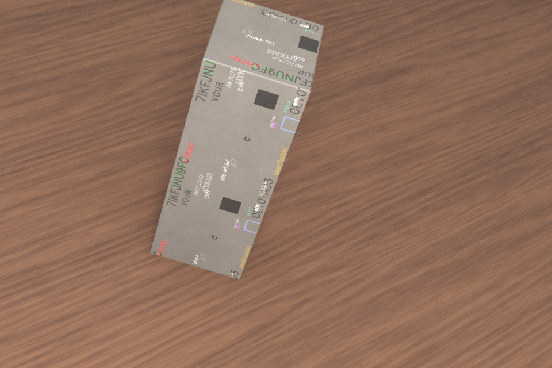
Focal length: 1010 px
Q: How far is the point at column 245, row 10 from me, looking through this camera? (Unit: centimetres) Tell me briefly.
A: Maybe 67.2 centimetres.
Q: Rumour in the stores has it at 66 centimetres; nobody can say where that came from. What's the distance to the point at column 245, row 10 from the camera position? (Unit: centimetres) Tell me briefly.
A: Close to 67.2 centimetres.
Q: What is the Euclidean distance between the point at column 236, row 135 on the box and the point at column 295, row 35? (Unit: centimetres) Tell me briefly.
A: 7.6 centimetres
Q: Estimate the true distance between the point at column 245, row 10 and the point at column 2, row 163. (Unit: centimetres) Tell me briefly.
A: That's roughly 24.2 centimetres.
